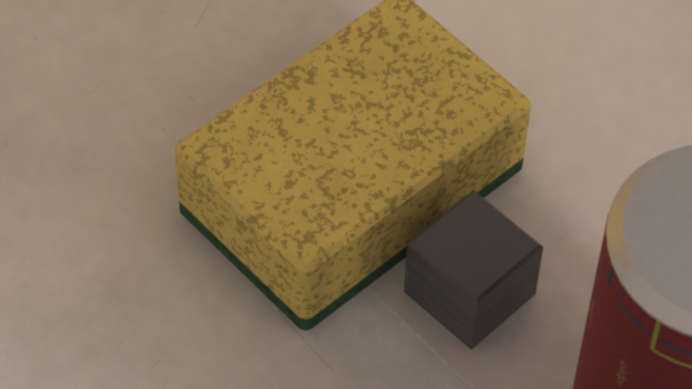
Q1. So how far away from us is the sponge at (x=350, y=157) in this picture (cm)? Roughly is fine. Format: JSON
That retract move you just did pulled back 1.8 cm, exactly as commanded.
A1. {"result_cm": 72}

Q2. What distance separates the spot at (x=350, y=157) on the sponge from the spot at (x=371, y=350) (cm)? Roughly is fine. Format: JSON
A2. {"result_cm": 6}

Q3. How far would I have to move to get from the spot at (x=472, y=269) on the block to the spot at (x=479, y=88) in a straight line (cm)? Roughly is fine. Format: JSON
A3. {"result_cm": 7}

